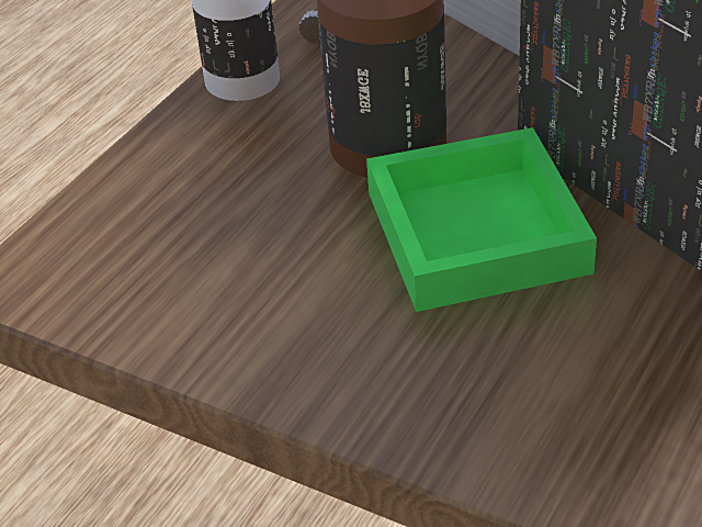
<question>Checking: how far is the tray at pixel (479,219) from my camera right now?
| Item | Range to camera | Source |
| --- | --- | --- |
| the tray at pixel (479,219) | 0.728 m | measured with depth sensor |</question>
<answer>0.728 m</answer>
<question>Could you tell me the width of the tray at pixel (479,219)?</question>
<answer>roughly 0.099 m</answer>
